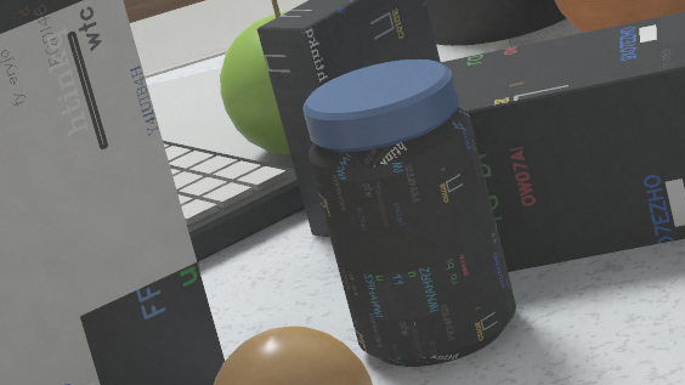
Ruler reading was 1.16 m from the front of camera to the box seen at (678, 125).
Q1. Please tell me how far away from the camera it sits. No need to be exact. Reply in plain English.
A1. That's 1.16 m.

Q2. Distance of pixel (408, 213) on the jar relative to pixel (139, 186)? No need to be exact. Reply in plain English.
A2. 0.11 m

